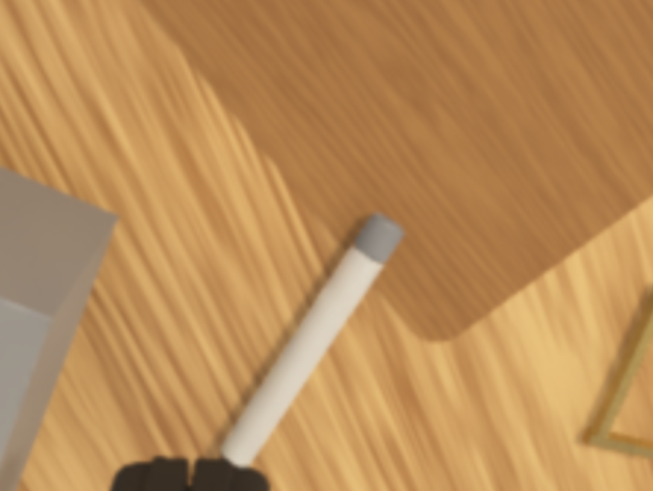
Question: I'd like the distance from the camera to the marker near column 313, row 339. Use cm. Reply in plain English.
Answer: The camera is separated from the marker near column 313, row 339 by 28.1 centimeters.

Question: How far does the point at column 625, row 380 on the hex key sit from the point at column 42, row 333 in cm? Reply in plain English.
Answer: In the real scene, the point at column 625, row 380 on the hex key and the point at column 42, row 333 are separated by 19.5 centimeters, point to point.

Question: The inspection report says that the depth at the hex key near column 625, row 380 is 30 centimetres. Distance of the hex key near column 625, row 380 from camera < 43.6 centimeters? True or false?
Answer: True

